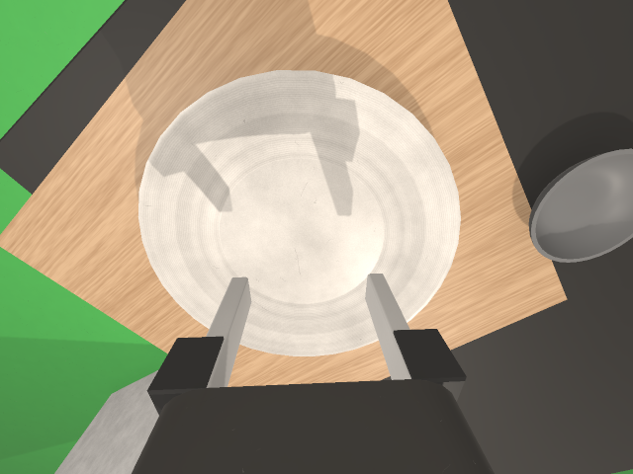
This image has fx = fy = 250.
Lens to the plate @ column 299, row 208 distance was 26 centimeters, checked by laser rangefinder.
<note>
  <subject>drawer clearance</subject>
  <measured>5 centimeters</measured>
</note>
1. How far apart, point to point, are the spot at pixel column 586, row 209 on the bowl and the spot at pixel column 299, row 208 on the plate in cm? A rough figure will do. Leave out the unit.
30
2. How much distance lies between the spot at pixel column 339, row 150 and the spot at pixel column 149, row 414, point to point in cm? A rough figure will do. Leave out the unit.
212
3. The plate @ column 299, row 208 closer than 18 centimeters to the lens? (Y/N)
N
